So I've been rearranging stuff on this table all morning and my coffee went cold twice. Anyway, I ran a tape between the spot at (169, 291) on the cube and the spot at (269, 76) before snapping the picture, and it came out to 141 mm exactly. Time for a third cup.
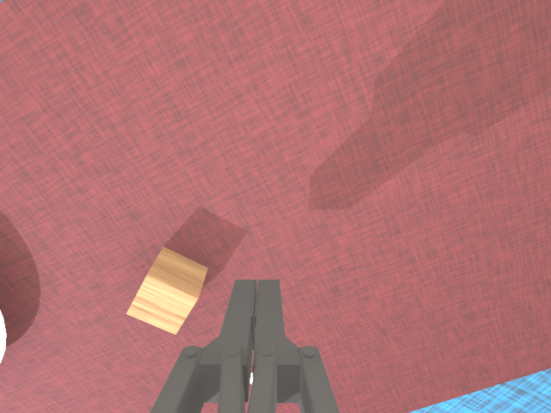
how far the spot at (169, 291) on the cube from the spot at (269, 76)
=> 141 mm
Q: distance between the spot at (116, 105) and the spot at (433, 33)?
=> Approximately 182 mm
